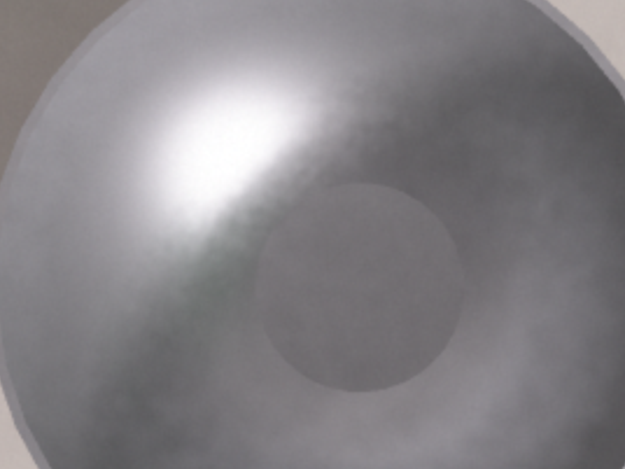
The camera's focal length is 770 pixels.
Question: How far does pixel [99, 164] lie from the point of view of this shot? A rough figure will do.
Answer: The depth of pixel [99, 164] is 25 centimetres.

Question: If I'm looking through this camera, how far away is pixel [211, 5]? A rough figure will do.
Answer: In camera coordinates, pixel [211, 5] has a depth of 23 centimetres.

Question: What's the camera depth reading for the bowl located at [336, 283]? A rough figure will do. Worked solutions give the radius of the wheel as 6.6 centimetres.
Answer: Seen from the camera, the bowl located at [336, 283] lies at a depth of 28 centimetres.

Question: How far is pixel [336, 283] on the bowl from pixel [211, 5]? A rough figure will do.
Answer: A string stretched from pixel [336, 283] on the bowl to pixel [211, 5] would measure 10 centimetres.

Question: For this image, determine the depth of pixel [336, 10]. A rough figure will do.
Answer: Pixel [336, 10] sits 24 centimetres from the camera.

